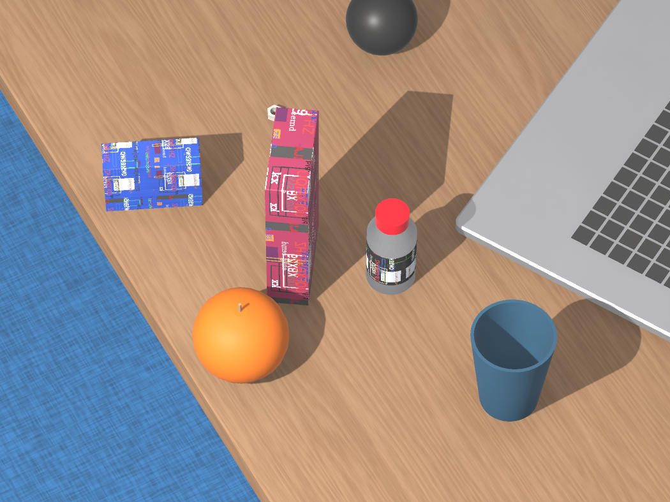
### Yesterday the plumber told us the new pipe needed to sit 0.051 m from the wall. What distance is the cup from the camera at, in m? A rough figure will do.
I'd say 3.1 m.

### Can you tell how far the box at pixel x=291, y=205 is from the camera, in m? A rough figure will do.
Maybe 3.1 m.

